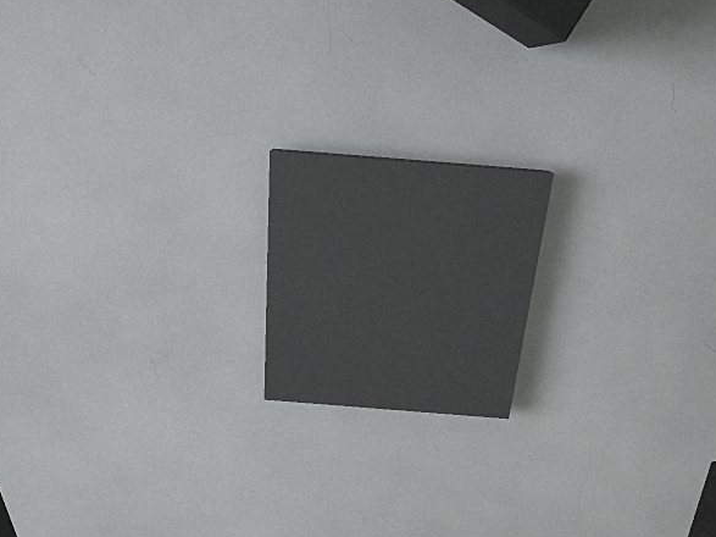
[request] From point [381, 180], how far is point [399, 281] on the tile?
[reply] Roughly 31mm.
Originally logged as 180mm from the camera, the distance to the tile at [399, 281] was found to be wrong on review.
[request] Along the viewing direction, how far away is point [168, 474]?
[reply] Roughly 205mm.
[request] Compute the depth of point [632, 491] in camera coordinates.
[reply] Roughly 201mm.
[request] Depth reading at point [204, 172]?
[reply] It's roughly 170mm from the lens.
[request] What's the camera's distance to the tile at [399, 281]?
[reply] Depth: 173mm.
